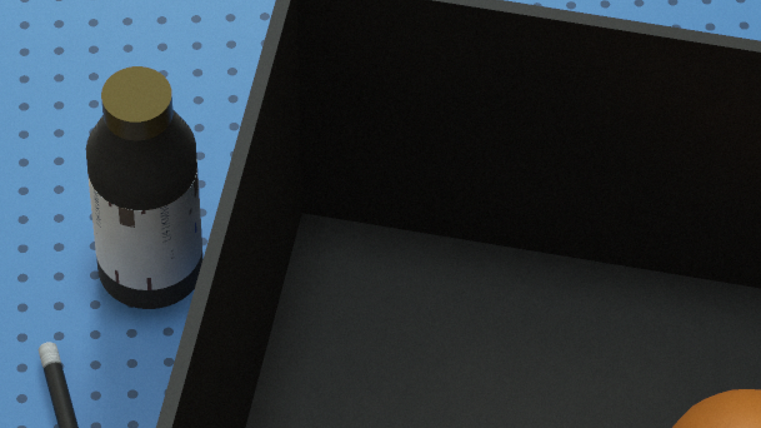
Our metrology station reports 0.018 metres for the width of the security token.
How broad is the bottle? About 0.05 metres.
